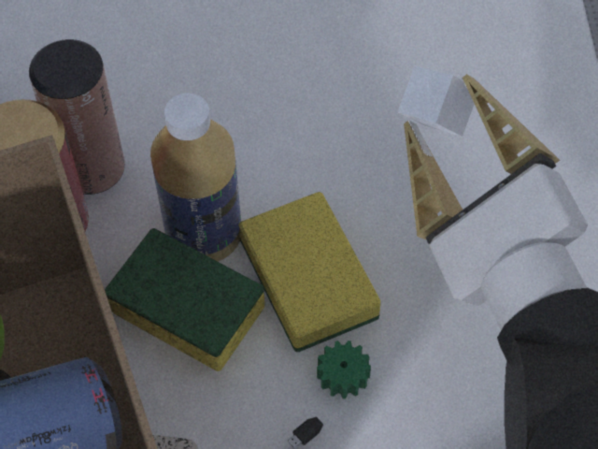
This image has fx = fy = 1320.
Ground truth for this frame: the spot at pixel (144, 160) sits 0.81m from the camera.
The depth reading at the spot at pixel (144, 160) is 0.81m.
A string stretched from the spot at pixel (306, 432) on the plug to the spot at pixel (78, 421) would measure 0.139m.
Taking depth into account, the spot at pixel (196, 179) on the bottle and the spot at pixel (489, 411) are 0.204m apart.
